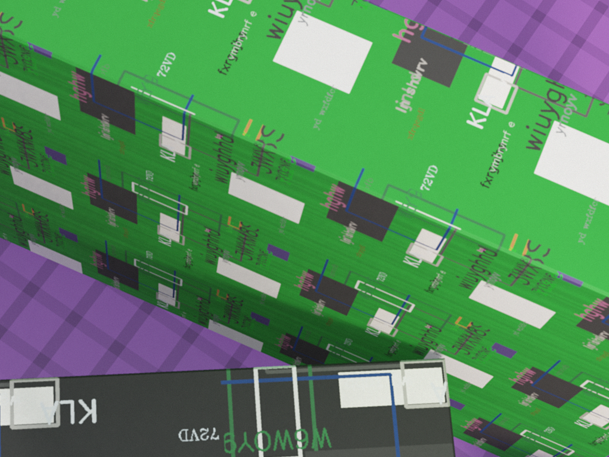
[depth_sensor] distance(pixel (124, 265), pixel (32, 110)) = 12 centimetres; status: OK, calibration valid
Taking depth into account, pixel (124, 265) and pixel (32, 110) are 12 centimetres apart.
